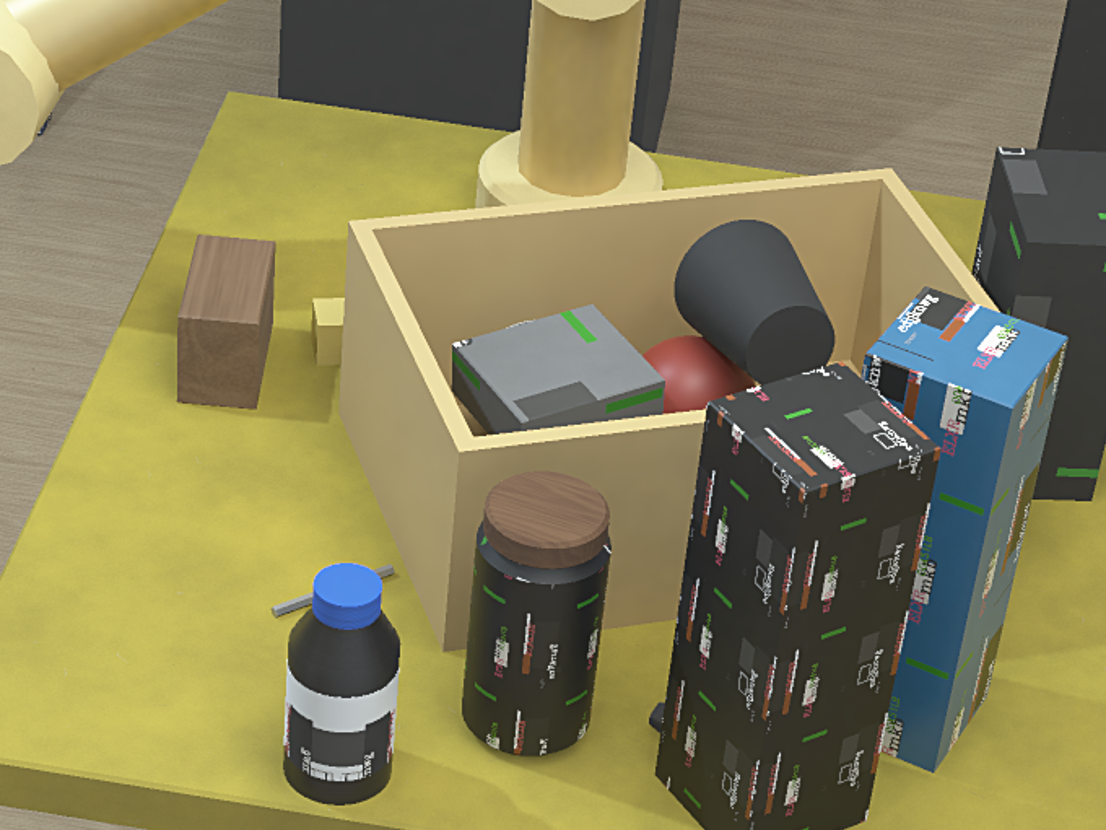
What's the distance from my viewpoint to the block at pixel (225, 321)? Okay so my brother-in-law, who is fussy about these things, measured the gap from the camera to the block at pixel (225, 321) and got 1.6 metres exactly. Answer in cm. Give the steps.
Distance from the camera = 160.0 cm (as stated)
Answer: 160.0 cm
